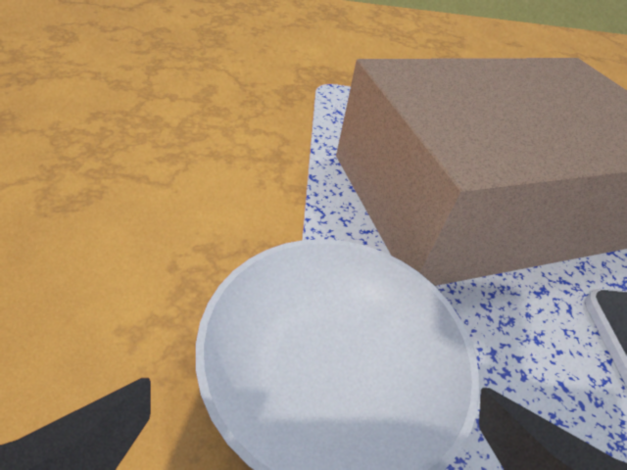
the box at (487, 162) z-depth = 199 mm.
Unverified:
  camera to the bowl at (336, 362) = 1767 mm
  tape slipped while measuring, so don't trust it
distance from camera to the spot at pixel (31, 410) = 168 mm.
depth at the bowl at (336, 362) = 194 mm.
